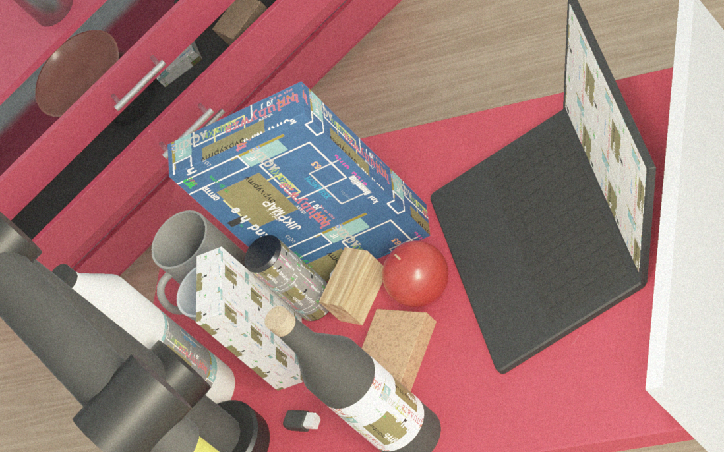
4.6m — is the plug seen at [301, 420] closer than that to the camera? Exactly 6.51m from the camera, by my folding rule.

Nope.

